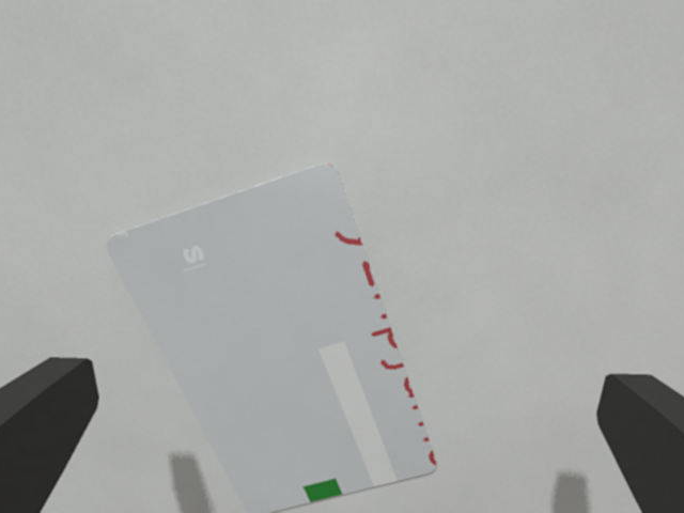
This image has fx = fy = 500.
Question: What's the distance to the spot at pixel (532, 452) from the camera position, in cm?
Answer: Approx. 13.1 cm

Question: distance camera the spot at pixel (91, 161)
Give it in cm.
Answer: Approx. 10.4 cm

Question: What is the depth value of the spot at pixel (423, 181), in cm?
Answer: Approx. 10.6 cm

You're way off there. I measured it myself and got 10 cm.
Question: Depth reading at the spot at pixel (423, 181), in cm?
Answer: 10 cm

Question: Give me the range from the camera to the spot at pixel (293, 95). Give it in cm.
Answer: Approx. 9.4 cm

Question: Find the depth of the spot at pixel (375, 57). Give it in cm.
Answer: Approx. 9.2 cm

